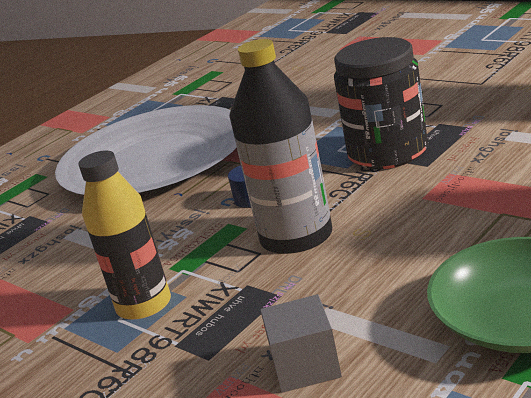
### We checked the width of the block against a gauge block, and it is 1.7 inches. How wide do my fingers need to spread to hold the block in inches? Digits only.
1.7

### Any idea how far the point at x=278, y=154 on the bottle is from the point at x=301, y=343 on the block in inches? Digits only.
7.3

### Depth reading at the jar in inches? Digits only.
31.8

